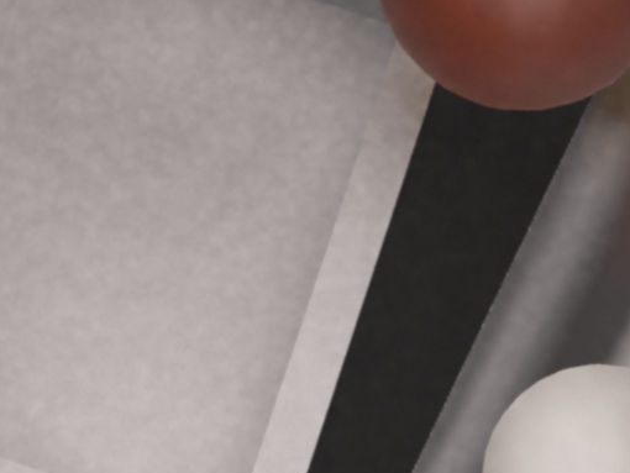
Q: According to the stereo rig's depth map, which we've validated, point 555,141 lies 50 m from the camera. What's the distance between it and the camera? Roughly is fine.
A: 50 m can't be right. It looks like about 50 centimetres.
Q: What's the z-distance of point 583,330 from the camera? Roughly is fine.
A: Roughly 42 centimetres
